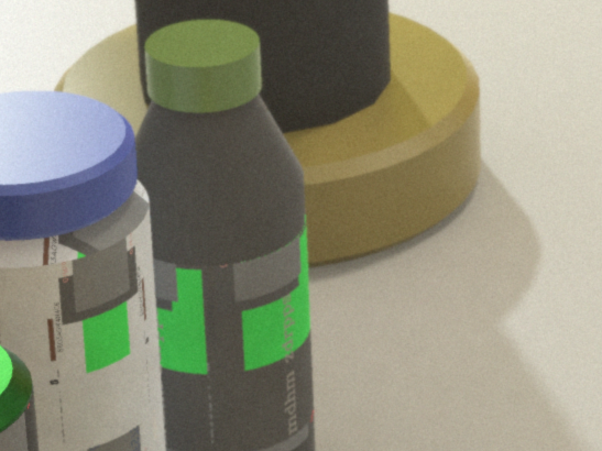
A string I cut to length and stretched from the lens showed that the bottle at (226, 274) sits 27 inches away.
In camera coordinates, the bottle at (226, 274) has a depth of 27 inches.
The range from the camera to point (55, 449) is 25.1 inches.
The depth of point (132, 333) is 25.1 inches.
